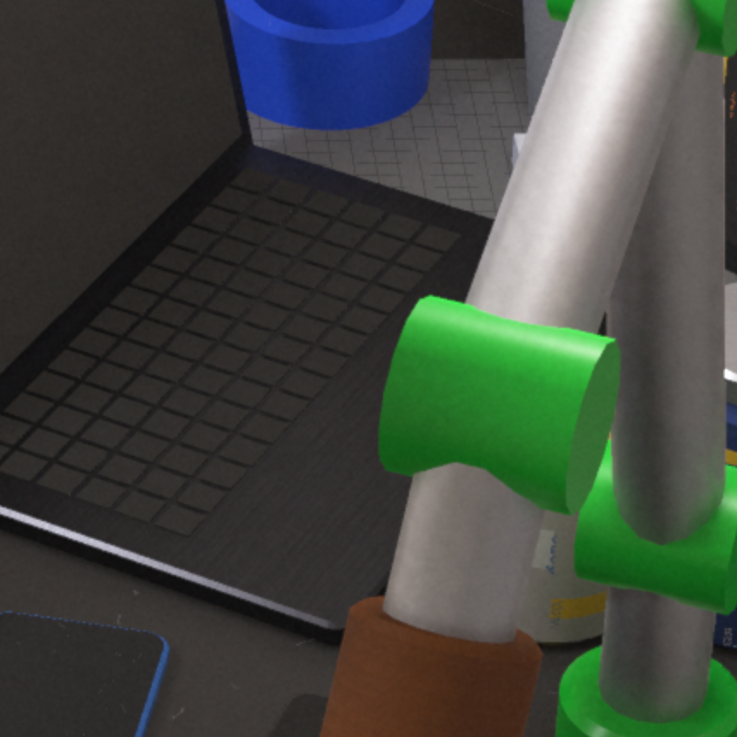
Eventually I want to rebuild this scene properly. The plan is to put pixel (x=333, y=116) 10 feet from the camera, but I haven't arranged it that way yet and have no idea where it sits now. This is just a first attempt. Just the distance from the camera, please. 7 feet.
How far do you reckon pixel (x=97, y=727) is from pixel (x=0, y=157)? 1 foot.
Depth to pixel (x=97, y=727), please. 6 feet.
